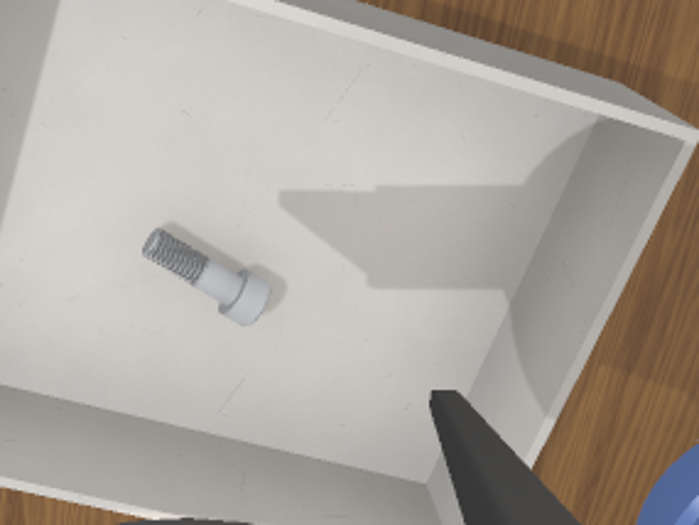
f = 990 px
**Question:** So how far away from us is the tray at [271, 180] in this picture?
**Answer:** It's roughly 29 cm from the lens.

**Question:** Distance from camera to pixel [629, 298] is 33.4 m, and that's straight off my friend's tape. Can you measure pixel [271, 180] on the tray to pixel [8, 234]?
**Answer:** approx 8 cm

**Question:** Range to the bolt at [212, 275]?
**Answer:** Roughly 28.6 cm from the viewpoint.

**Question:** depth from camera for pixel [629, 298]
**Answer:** Roughly 33.4 cm. The 33.4 m figure must have the wrong number or unit.

